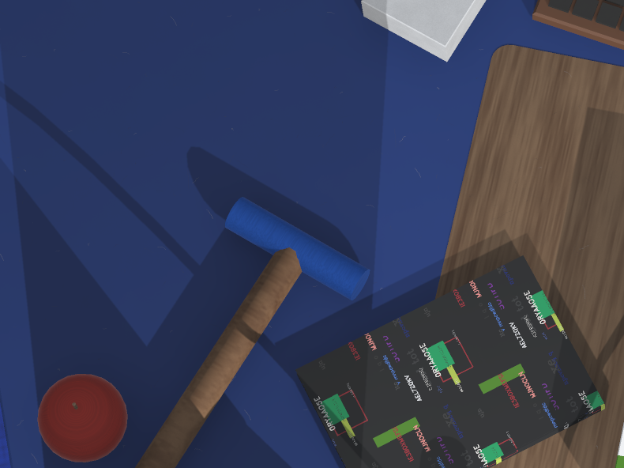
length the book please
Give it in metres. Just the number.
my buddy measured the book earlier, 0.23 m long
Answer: 0.23
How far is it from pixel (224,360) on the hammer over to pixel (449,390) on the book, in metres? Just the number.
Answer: 0.2
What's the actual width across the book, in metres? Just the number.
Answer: 0.16
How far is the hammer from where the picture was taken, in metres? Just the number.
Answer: 2.69
